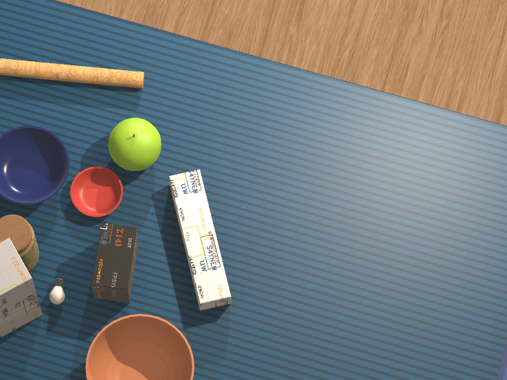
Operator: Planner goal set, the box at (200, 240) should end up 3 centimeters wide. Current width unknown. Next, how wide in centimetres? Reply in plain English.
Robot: The box at (200, 240) measures 5 centimeters across.
